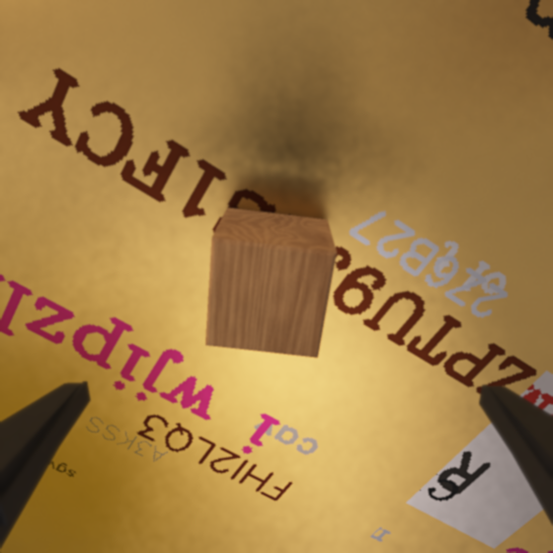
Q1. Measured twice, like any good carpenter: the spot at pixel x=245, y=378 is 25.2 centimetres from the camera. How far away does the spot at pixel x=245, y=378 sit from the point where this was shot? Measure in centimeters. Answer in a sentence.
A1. The depth is 25.2 centimetres.

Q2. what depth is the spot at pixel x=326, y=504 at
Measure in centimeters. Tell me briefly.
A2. Depth: 28.8 centimetres.

